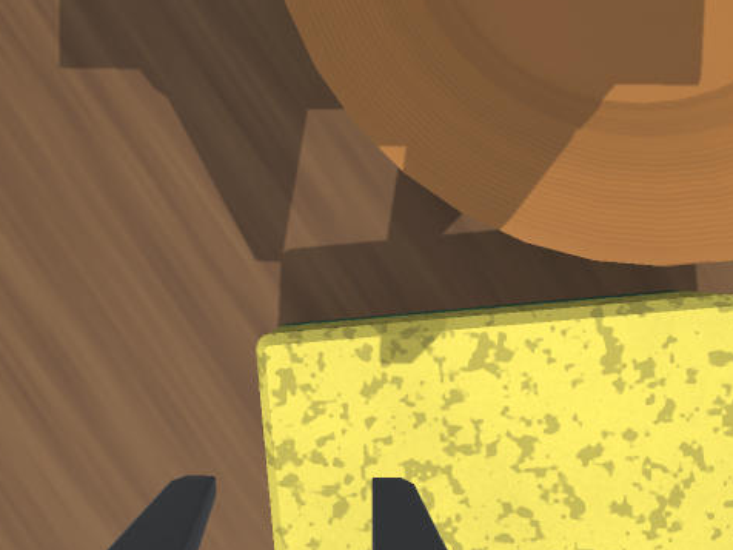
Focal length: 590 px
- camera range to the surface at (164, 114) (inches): 5.1
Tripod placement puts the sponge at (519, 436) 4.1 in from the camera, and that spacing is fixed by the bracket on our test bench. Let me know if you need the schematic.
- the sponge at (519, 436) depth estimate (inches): 4.1
